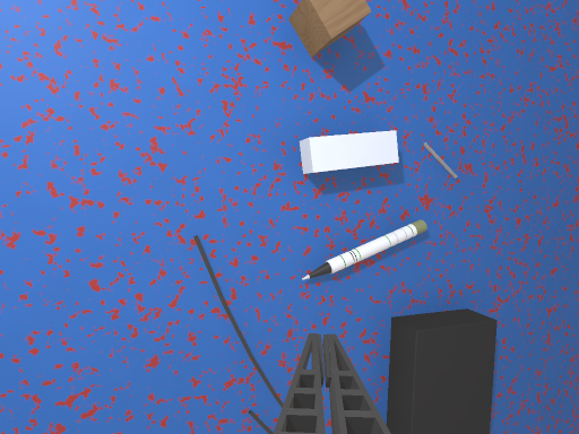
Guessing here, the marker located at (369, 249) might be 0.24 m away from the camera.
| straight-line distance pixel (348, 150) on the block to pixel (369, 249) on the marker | 0.097 m |
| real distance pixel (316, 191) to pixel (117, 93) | 0.182 m |
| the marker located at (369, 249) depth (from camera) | 0.329 m |
